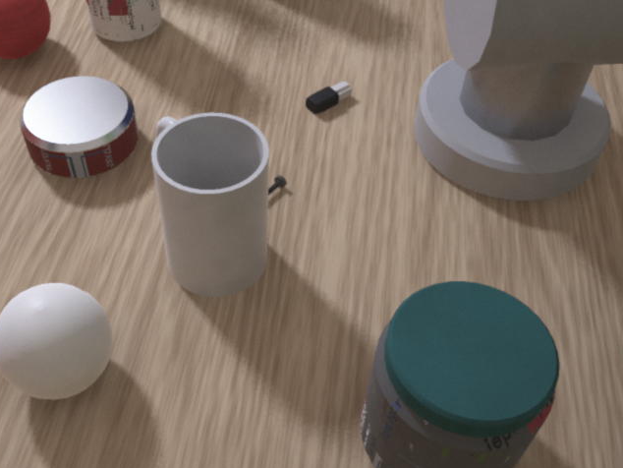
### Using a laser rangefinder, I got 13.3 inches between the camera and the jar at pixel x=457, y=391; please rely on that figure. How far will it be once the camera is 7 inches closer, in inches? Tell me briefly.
That would be 6.3 inches.

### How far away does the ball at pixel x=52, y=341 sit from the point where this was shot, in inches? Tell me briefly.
The depth is 15 inches.

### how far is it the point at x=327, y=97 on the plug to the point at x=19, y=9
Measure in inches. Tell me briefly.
Straight line: 10.1 inches.

